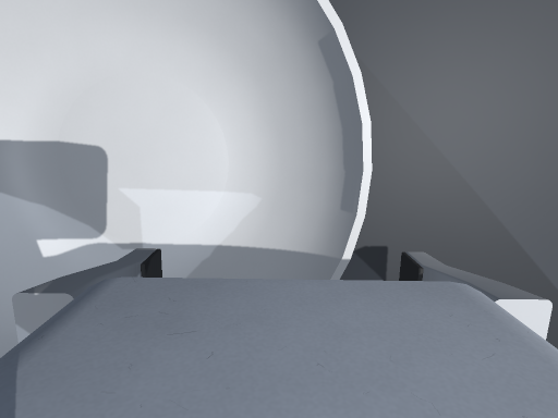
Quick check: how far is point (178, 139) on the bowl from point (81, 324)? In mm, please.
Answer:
104
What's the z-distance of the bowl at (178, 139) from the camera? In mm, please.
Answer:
153
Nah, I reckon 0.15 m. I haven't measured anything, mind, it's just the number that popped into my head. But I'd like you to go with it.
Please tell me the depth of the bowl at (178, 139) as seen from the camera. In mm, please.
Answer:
153
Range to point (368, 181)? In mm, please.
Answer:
119
